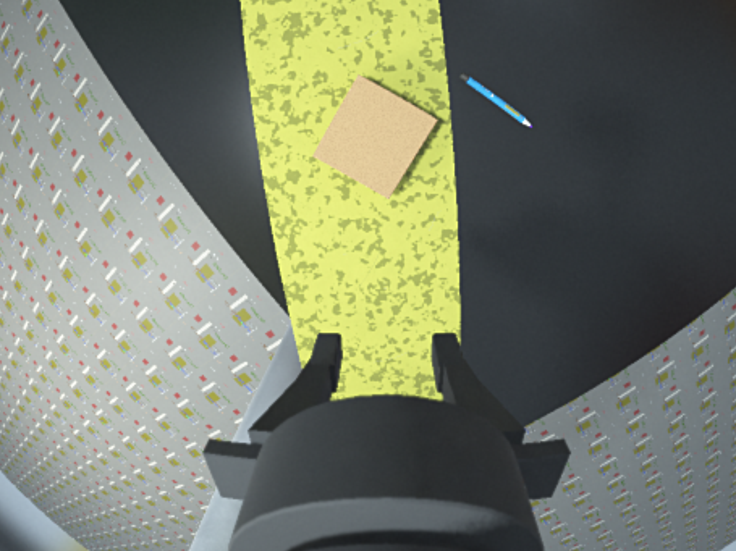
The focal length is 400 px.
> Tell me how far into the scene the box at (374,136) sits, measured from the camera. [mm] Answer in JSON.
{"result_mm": 350}
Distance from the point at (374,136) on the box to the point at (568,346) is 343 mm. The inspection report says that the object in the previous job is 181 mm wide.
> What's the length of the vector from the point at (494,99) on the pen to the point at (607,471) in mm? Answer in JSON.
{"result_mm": 1898}
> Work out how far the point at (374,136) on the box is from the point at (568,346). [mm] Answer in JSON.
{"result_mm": 343}
